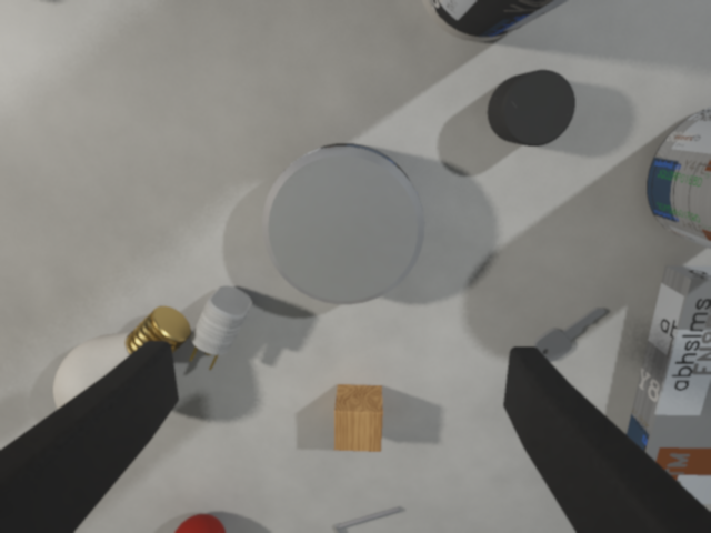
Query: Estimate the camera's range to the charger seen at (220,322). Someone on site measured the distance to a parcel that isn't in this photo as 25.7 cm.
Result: Looks like 24.8 cm.
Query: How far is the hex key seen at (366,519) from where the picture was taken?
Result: Somewhere near 33.5 cm.
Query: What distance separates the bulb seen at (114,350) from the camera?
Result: About 25 cm.
